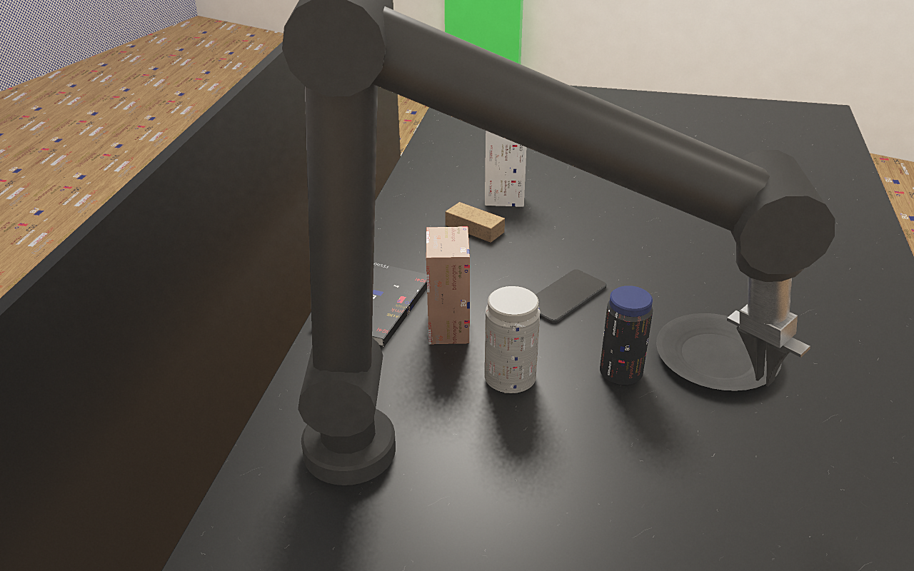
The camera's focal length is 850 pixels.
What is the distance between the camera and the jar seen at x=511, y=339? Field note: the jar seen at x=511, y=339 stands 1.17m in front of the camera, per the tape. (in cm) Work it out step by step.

Depth = 117.0 cm, as given
No estimate is needed, so the answer is 117.0 cm.
